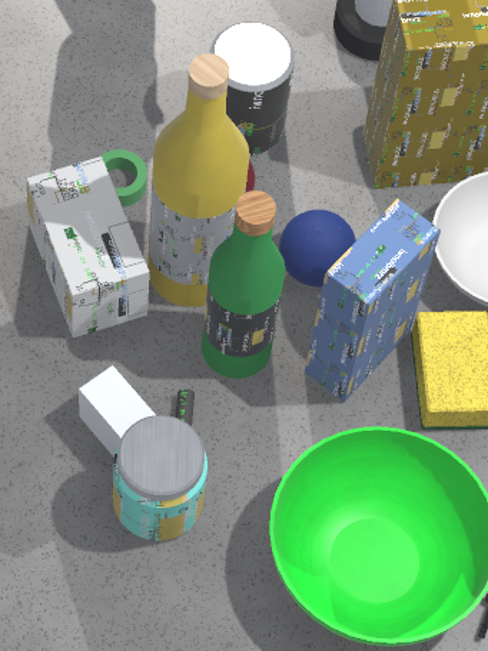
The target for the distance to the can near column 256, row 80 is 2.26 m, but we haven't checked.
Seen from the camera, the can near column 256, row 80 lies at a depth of 1.67 m.
